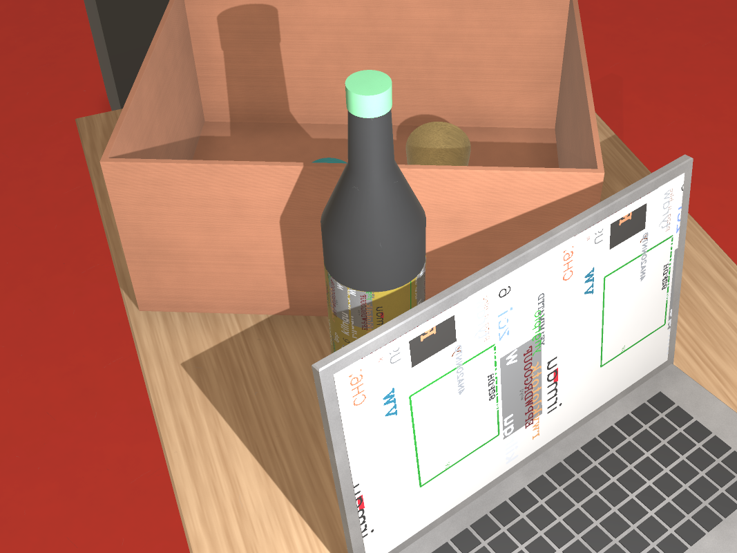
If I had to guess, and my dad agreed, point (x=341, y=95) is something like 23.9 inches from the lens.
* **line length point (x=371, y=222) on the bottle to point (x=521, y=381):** 6.3 inches.
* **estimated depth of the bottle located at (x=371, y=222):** 27.4 inches.
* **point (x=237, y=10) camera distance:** 41.2 inches.
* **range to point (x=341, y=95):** 43.6 inches.
